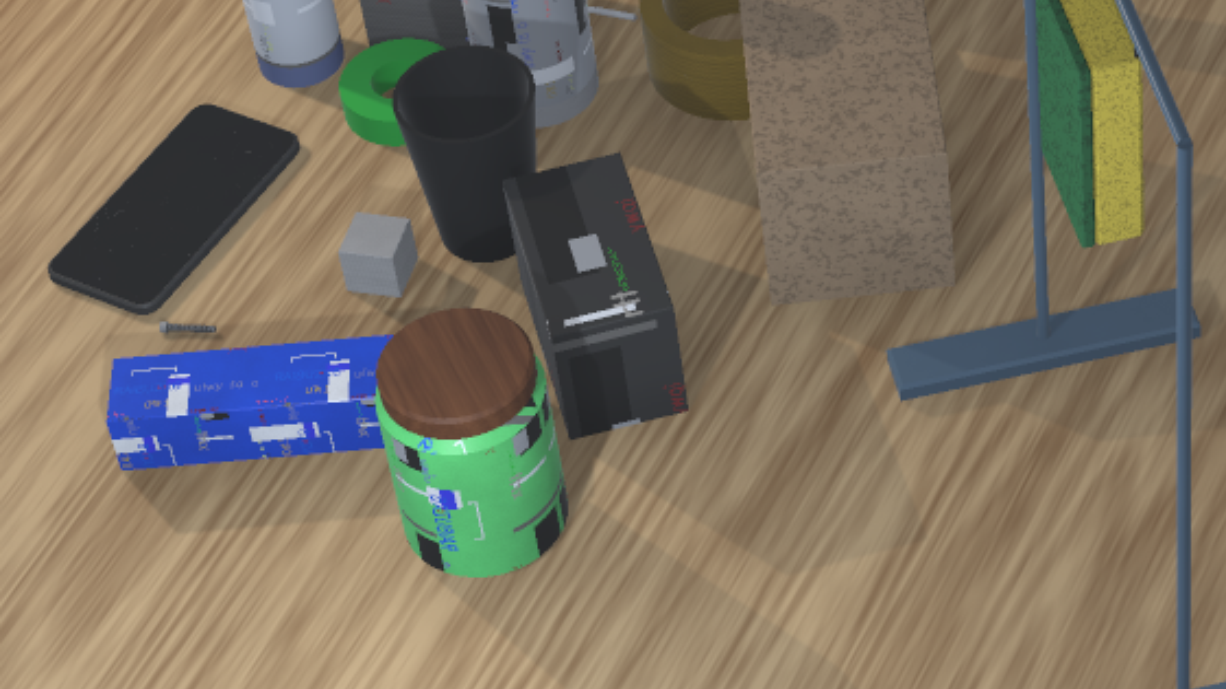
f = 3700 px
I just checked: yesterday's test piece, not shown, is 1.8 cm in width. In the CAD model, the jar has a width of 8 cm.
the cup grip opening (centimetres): 6
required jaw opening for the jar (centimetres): 8
